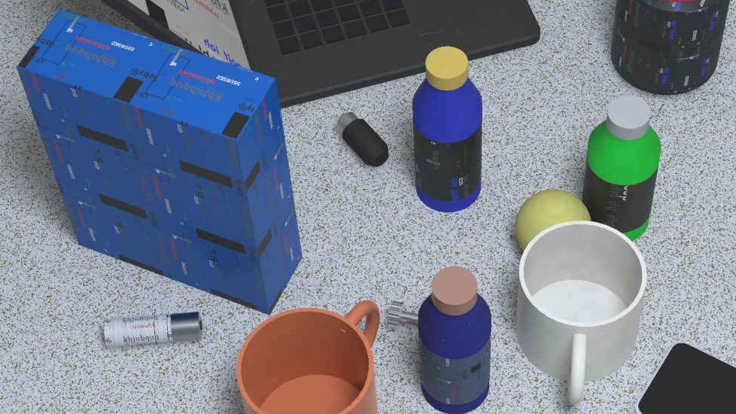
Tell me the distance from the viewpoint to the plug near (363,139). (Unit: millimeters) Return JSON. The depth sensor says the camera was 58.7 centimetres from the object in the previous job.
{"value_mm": 1253}
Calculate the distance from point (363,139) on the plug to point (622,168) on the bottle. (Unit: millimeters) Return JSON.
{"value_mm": 220}
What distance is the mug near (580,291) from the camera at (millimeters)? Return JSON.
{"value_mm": 1183}
